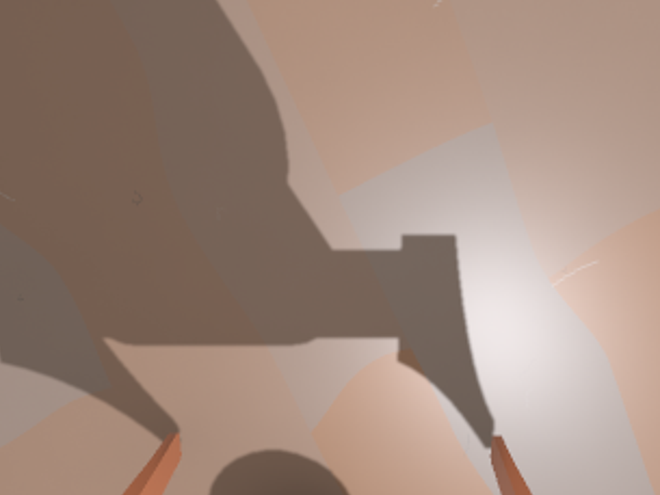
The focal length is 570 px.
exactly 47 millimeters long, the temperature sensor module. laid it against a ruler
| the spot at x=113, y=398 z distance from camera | 155 millimeters |
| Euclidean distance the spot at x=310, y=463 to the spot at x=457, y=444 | 41 millimeters |
